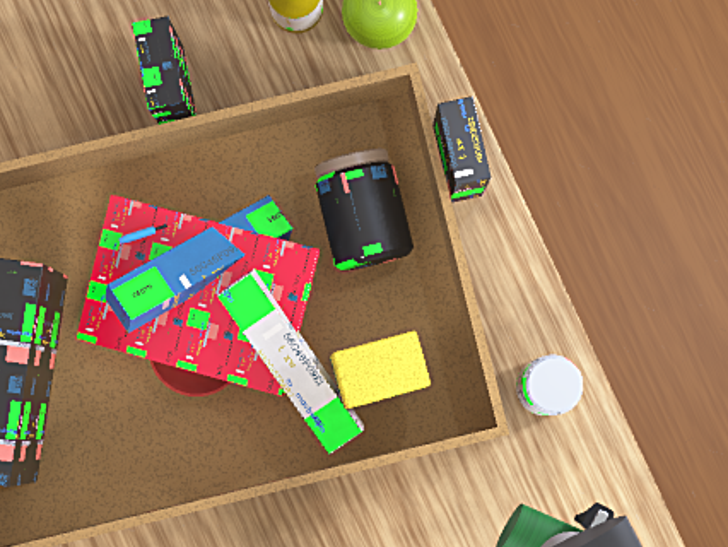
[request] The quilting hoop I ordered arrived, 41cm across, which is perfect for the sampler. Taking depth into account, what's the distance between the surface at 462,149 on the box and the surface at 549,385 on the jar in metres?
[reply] Roughly 0.26 meters
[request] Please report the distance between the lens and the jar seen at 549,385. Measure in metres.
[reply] Roughly 2.07 meters
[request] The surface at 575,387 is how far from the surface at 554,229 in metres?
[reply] Roughly 1.04 meters
